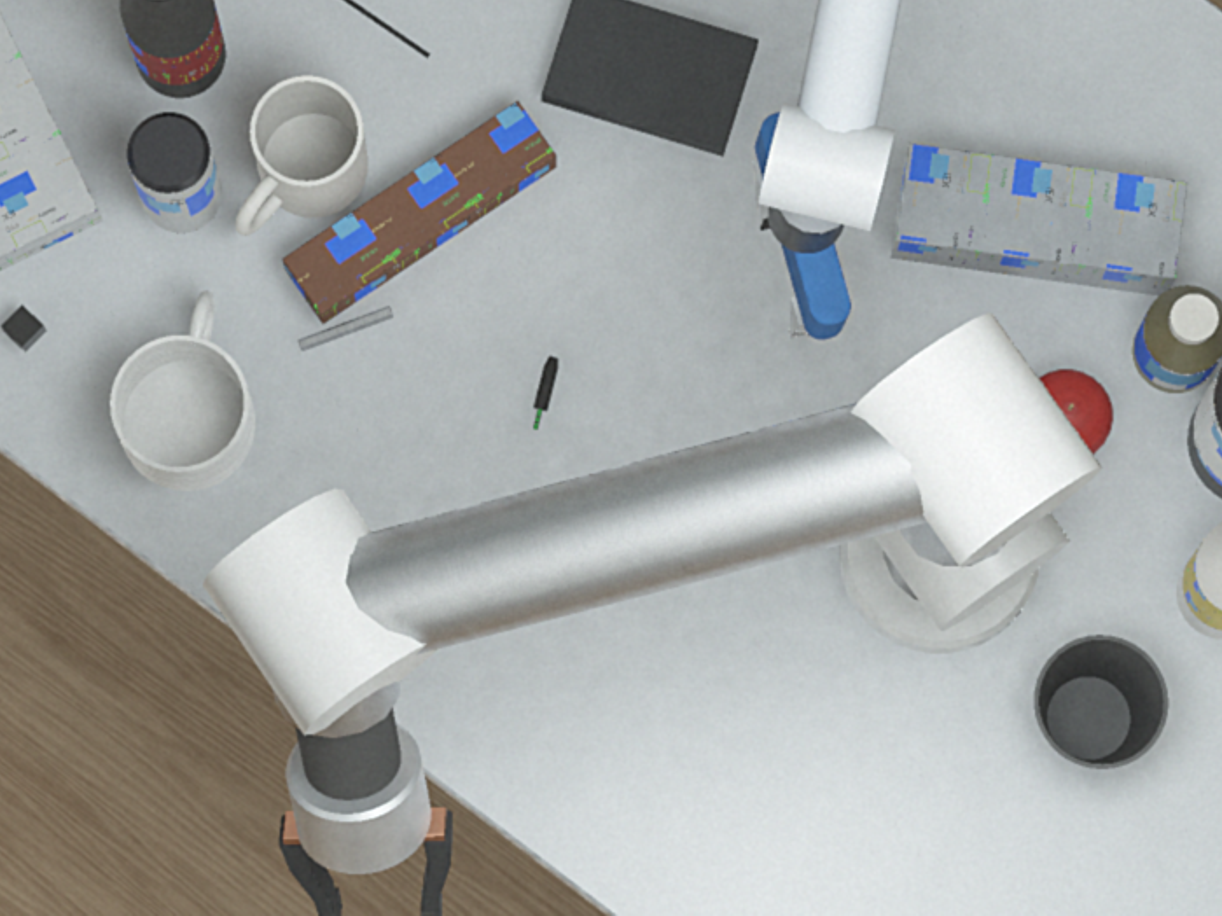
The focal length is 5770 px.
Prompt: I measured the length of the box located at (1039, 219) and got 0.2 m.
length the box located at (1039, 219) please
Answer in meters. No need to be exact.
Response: 0.2 m.

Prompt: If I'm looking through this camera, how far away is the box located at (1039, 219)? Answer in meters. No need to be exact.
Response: 4.1 m.

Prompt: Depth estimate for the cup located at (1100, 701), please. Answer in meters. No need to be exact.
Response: 4.1 m.

